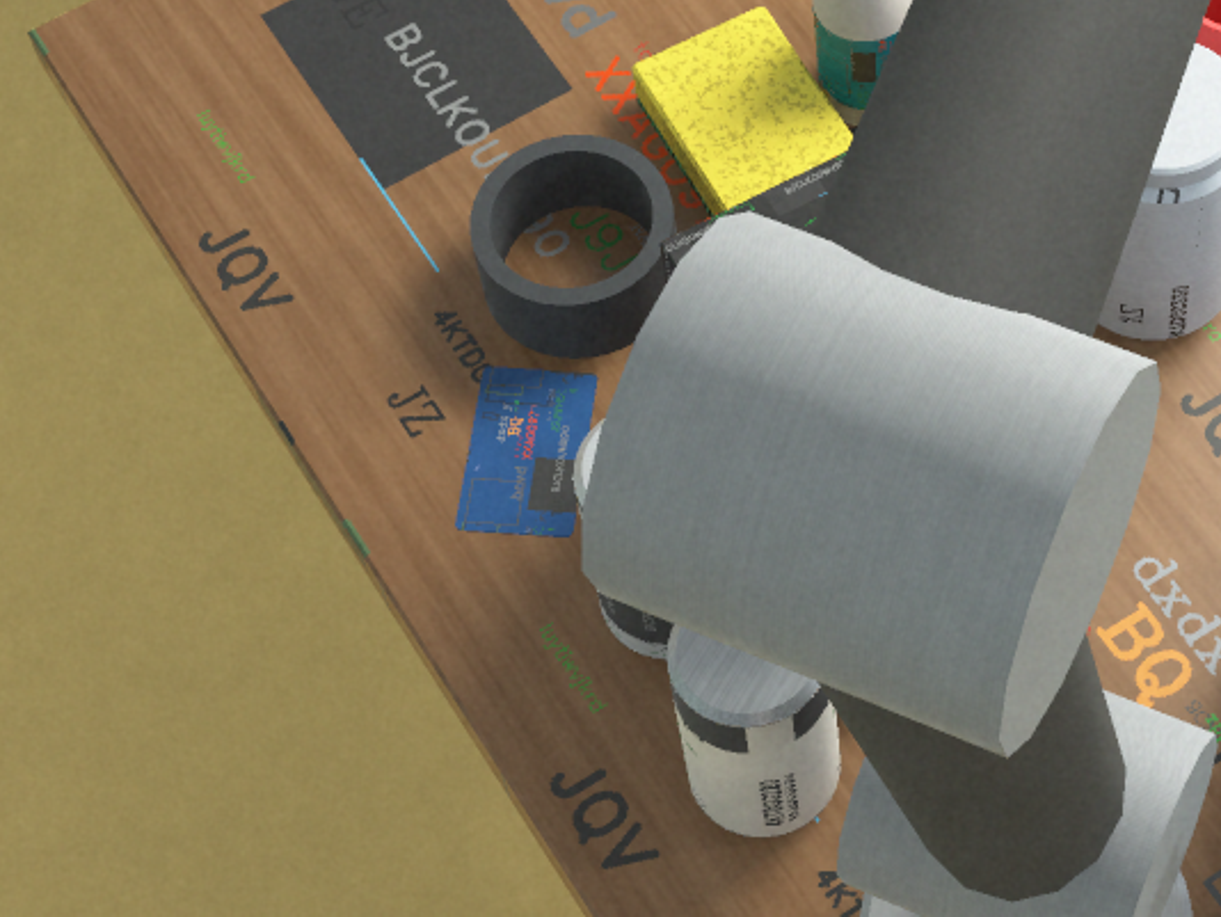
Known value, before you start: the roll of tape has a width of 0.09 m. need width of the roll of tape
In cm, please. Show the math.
Actual span = 9.0 cm (from the question)
So the width is 9.0 cm.
